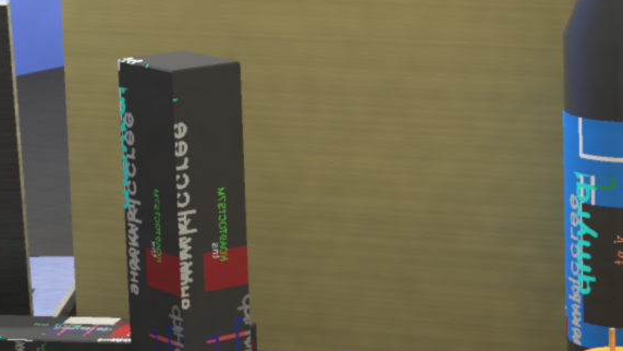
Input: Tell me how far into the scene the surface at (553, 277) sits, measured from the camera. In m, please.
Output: 1.4
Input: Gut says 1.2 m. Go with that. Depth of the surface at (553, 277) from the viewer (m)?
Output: 1.4
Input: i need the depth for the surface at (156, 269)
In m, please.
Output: 1.2
